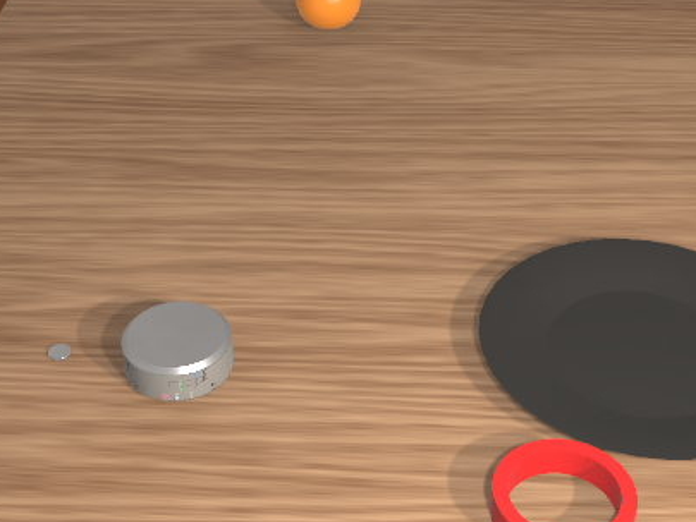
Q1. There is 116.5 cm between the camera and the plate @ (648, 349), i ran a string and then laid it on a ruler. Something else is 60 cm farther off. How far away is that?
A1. Going by the figure you gave, it's 176.5 cm.

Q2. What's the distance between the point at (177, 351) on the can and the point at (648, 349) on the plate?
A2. Measured in 3D, the distance from the point at (177, 351) on the can to the point at (648, 349) on the plate is 43.8 cm.

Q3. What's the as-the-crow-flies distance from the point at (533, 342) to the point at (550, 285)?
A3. The direct distance between the point at (533, 342) and the point at (550, 285) works out to 8.4 cm.

